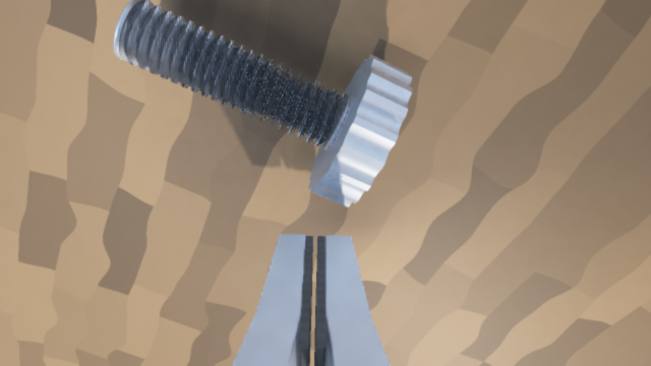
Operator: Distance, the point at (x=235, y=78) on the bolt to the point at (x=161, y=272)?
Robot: 7.6 centimetres
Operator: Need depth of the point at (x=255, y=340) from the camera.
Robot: 6.1 centimetres
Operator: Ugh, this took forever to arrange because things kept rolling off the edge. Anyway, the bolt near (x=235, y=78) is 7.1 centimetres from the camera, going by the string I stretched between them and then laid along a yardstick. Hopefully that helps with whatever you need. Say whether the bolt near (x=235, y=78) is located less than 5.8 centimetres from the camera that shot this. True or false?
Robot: false
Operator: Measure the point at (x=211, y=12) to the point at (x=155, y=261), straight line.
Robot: 7.4 centimetres
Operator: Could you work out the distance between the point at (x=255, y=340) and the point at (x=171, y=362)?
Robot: 10.2 centimetres
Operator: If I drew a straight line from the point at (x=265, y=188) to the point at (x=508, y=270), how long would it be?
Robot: 7.2 centimetres
